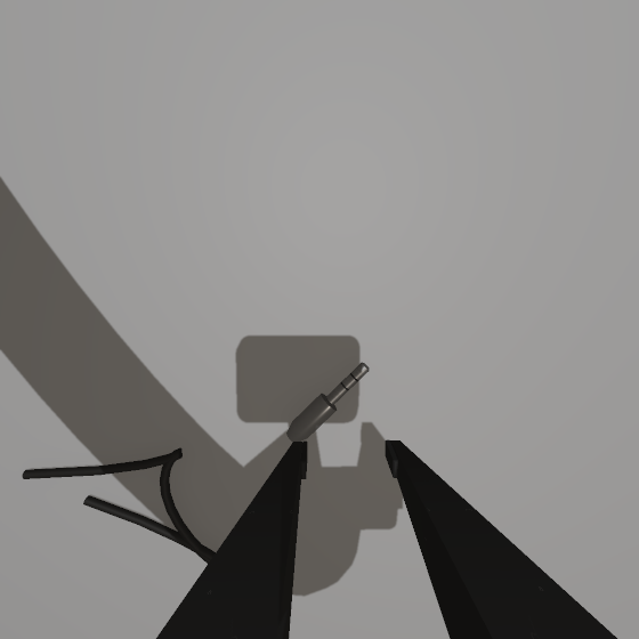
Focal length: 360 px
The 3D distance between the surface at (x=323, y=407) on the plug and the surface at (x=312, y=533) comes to 3.4 in.
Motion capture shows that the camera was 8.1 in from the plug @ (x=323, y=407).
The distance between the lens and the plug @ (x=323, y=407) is 8.1 in.
